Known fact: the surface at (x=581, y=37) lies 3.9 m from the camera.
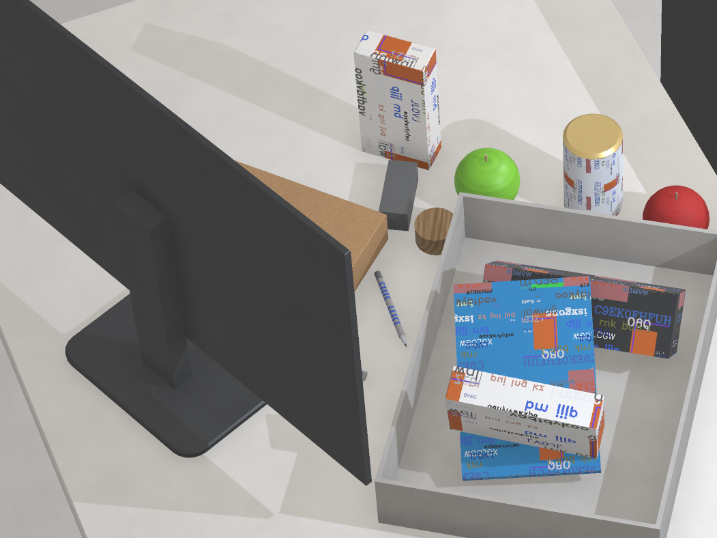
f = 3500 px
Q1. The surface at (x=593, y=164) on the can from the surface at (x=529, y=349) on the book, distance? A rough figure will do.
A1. I get 0.2 m.

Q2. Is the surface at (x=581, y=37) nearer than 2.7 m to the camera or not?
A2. No

